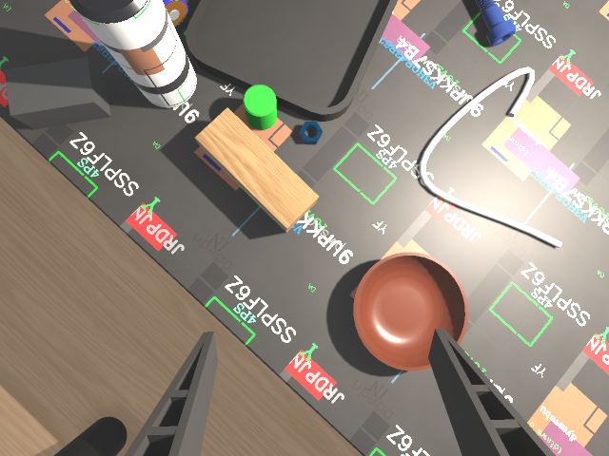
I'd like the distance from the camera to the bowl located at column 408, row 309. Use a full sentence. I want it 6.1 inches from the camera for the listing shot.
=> Seen from the camera, the bowl located at column 408, row 309 lies at a depth of 13.9 inches.
